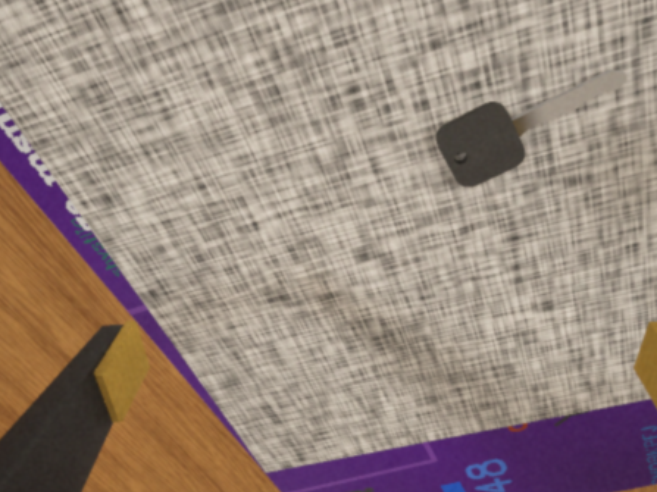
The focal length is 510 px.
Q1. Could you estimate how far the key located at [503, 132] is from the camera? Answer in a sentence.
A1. The range from the camera to the key located at [503, 132] is 138 millimeters.

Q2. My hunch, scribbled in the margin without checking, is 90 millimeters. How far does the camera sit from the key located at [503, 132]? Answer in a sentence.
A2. The camera is separated from the key located at [503, 132] by 138 millimeters.

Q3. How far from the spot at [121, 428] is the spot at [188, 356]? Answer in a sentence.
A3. The Euclidean distance from the spot at [188, 356] to the spot at [121, 428] measures 1224 millimeters.

